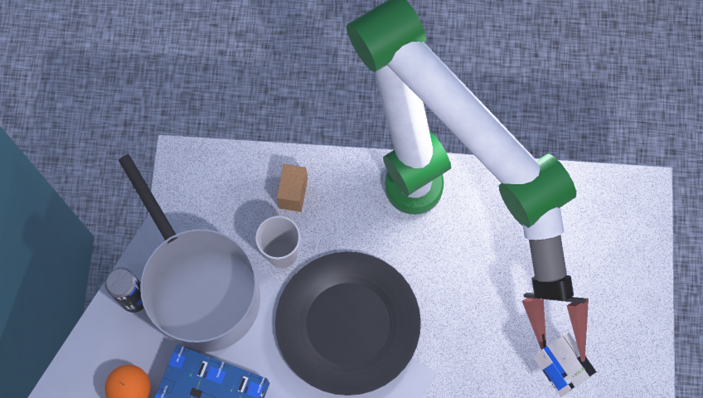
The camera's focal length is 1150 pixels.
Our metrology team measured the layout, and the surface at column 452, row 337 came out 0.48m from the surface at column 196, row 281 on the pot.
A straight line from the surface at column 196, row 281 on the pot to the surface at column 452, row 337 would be 0.48m long.
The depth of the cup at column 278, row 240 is 2.14m.
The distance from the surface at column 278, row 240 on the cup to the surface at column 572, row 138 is 1.24m.
